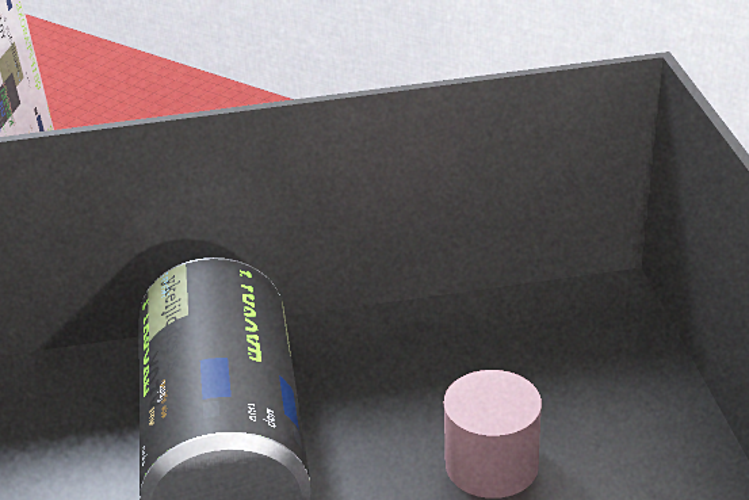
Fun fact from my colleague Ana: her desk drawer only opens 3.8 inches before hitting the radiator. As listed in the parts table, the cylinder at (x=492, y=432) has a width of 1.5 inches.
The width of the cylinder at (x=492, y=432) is 1.5 inches.
